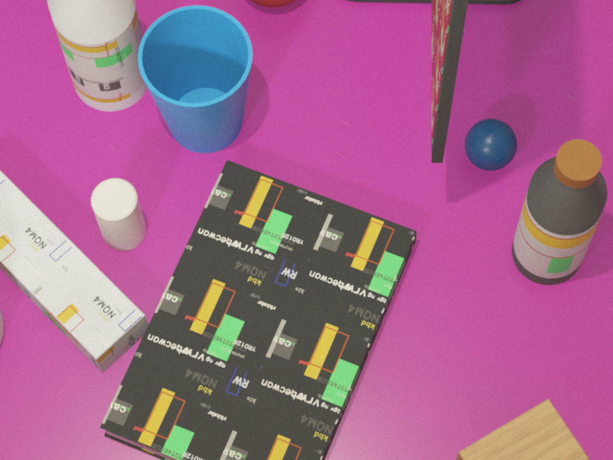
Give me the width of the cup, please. 0.079 m
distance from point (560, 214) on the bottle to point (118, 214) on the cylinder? 0.316 m
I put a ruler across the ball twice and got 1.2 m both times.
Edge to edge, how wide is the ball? That 1.2 m doesn't fit this picture. I'd estimate 0.039 m.
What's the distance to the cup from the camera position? 1.236 m
